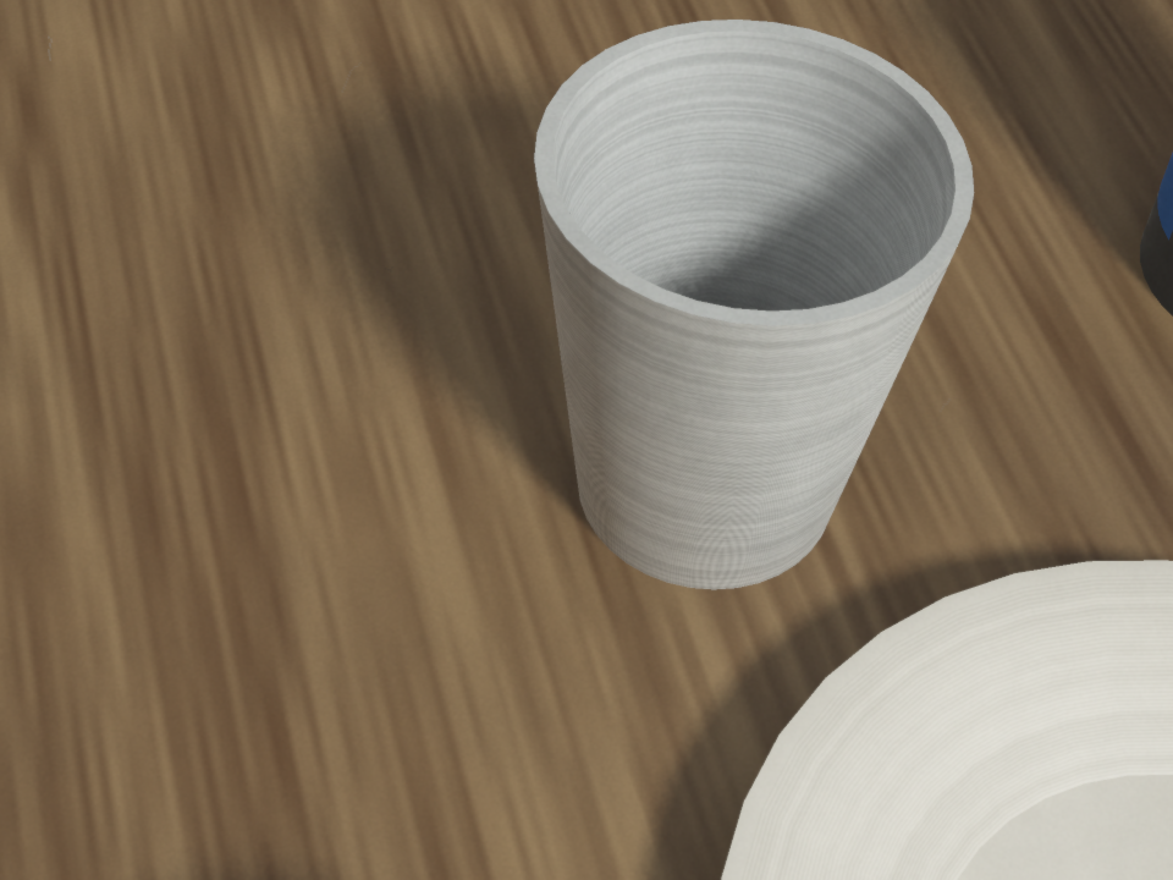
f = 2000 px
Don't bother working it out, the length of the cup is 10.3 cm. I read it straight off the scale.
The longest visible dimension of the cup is 10.3 cm.
